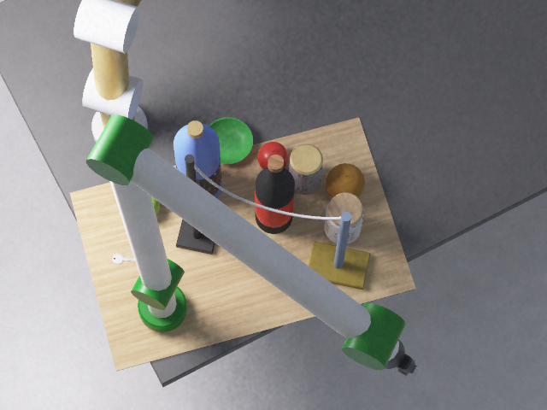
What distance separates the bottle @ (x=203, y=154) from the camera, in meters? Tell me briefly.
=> 2.98 m.
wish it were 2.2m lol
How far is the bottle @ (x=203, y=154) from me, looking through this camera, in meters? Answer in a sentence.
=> The depth is 2.98 m.
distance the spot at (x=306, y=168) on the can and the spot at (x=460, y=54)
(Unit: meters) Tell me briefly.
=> approx 0.47 m
